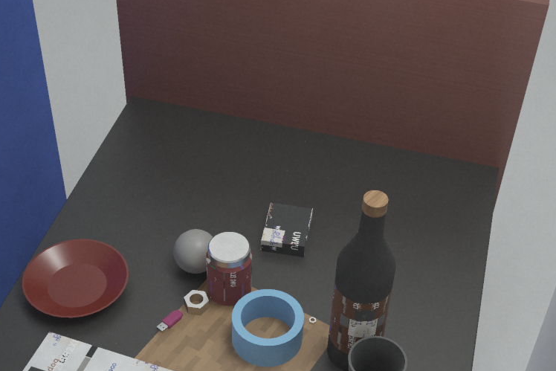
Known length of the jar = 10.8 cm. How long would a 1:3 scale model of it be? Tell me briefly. That comes to 3.6 cm.
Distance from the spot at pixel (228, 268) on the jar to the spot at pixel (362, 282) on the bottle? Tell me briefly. Straight line: 22.9 cm.
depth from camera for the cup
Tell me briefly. Depth: 125.7 cm.
